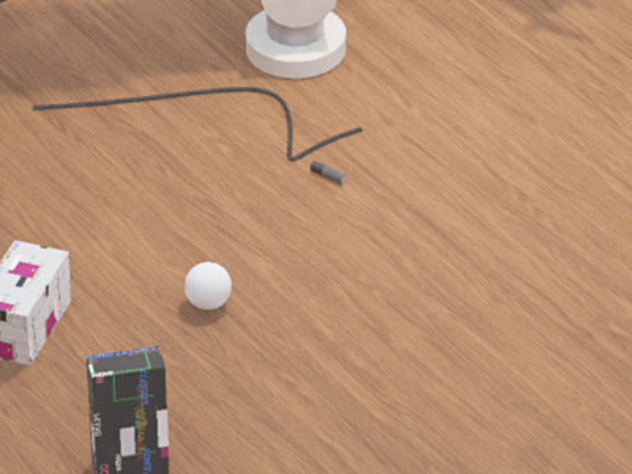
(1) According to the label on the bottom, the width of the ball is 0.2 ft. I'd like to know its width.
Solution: 0.2 ft
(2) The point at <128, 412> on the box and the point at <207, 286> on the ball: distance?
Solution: 1.1 ft
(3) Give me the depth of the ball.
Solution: 17 ft
